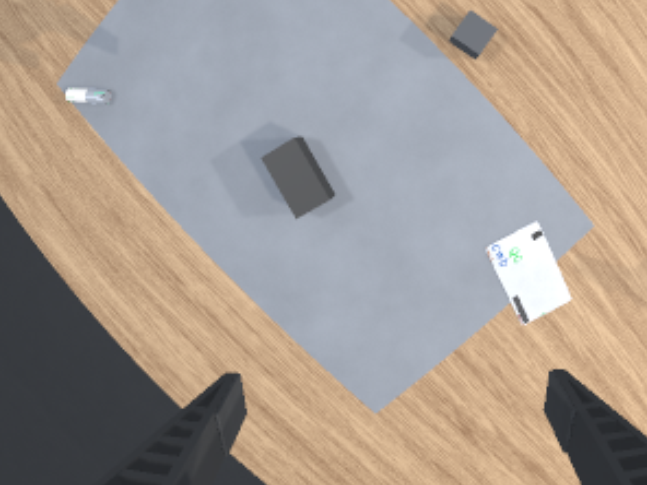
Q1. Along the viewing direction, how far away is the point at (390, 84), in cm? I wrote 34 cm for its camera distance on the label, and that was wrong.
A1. about 40.2 cm

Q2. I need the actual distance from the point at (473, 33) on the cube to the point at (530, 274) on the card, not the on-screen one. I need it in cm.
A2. about 21.8 cm

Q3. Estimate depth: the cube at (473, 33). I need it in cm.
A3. about 35.6 cm

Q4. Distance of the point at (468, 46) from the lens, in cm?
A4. about 35.9 cm

